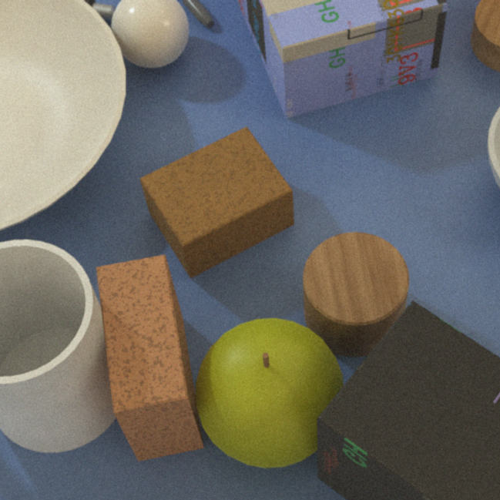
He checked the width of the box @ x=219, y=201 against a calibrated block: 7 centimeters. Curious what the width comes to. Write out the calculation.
Real span = 7.0 cm (given)
There's nothing to calculate: the width is 7.0 cm.
